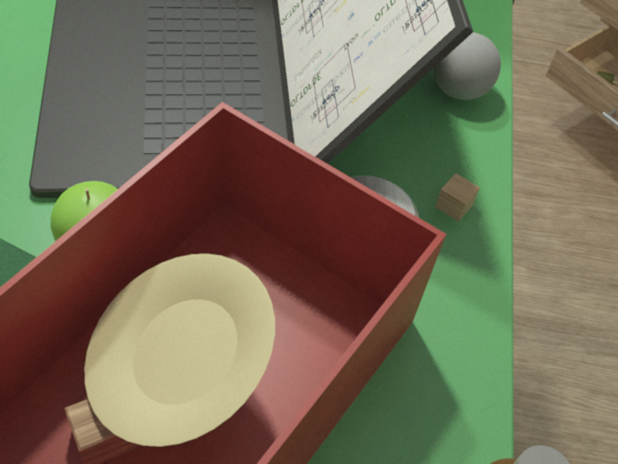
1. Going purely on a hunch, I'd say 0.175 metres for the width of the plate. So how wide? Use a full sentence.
The true width of the plate is 0.14 metres.
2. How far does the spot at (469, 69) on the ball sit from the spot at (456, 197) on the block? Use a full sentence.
From the spot at (456, 197) on the block to the spot at (469, 69) on the ball it is 0.143 metres.
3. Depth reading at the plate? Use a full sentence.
Seen from the camera, the plate lies at a depth of 0.541 metres.
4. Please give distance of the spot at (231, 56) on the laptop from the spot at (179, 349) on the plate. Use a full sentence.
The straight-line distance between the spot at (231, 56) on the laptop and the spot at (179, 349) on the plate is 0.363 metres.
